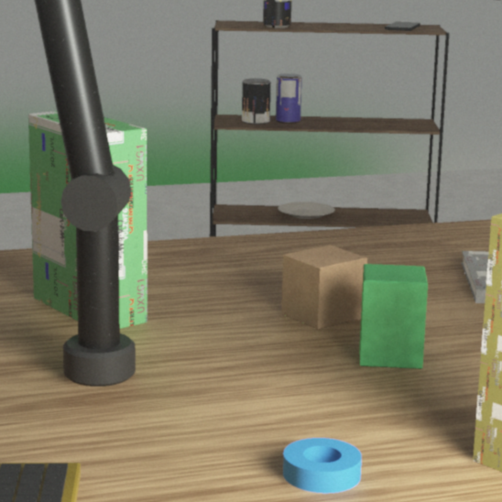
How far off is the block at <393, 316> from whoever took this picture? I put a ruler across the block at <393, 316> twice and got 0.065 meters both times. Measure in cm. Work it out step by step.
Actual size ≈ 6.5 cm (from the question)
Edge pixels: (361, 314), (425, 317)
Size in the image = √((425 − 361)² + (317 − 314)²) = 64 px
Focal length ≈ 1250 px
Distance from the camera = focal length × actual size ÷ size in the image = 1250 × 6.5 ÷ 64 = 127.0 cm
